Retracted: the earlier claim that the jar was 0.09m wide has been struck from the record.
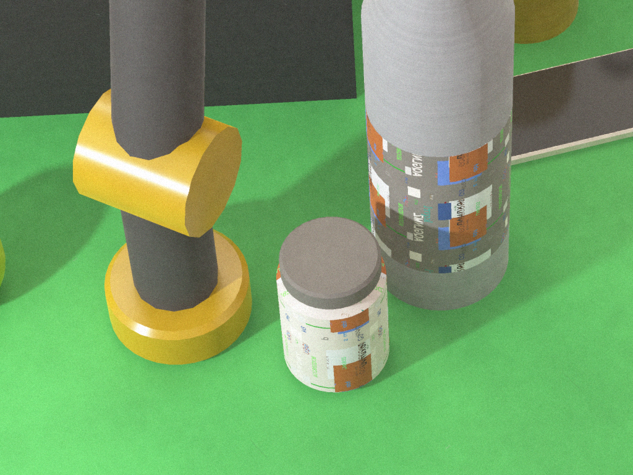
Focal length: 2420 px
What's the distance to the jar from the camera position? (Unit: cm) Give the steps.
Actual span ≈ 6.5 cm
Opposite edges: (279, 307), (387, 301)
Span in pixels = sqrt((387 - 279)^2 + (307 - 301)^2) = 108 px
Distance from the camera = focal length * actual span / span in pixels = 2420 * 6.5 / 108 = 145.6 cm
